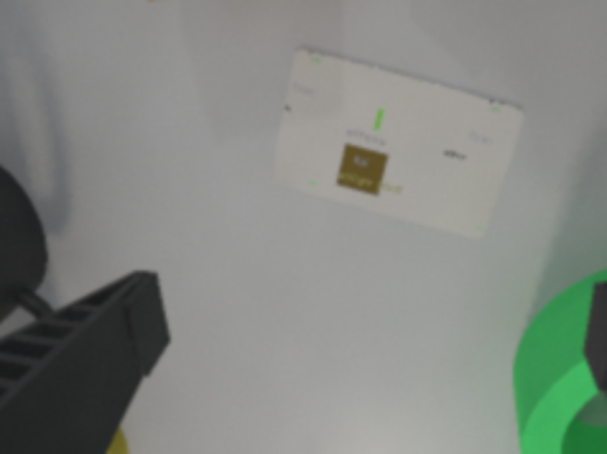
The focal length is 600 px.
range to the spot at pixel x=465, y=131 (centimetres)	20.8
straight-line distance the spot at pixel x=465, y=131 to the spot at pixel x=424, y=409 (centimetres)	13.3
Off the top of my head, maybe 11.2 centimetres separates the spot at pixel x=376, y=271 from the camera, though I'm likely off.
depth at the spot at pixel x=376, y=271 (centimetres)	24.1
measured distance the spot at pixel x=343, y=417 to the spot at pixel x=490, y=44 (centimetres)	18.3
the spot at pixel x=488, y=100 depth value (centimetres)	20.1
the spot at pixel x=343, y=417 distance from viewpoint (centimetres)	27.9
